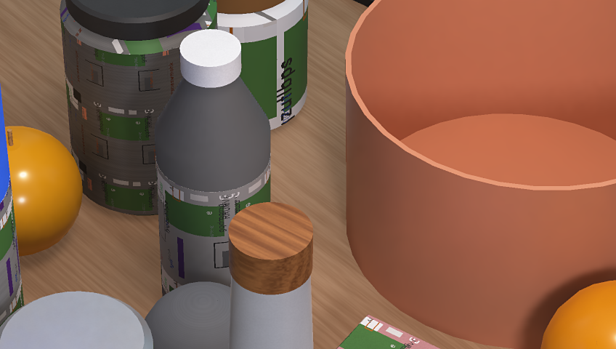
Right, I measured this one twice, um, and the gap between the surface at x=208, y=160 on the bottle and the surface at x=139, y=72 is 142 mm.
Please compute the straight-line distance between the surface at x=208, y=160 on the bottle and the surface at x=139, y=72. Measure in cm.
14.2 cm
